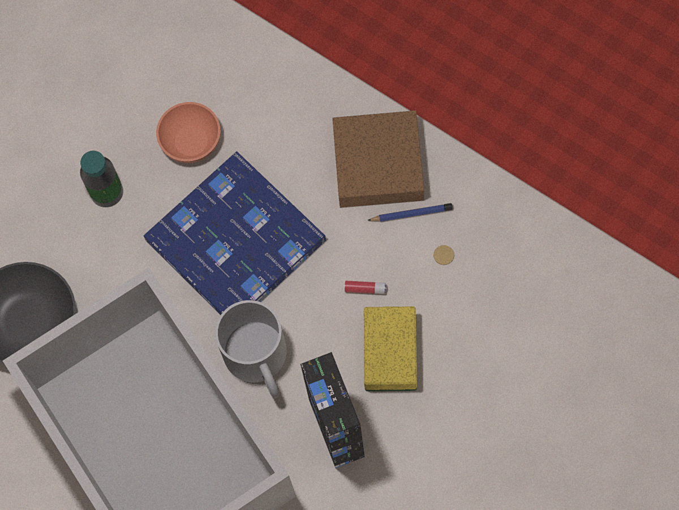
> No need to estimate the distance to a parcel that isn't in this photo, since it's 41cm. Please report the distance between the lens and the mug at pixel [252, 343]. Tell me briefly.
Looks like 206cm.
